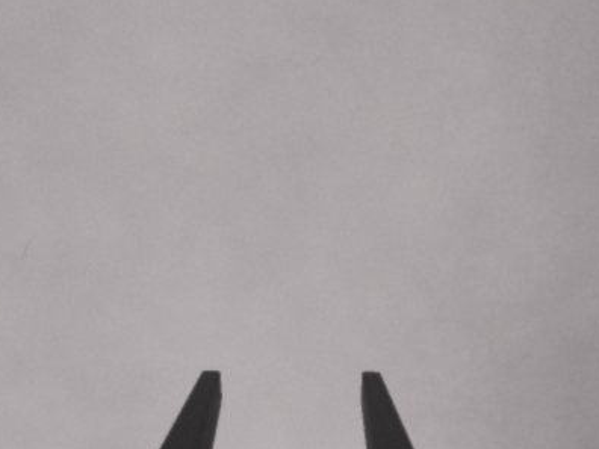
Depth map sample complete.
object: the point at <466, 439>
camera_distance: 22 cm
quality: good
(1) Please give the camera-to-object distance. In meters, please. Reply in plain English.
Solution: From what you told me, 0.22 m.
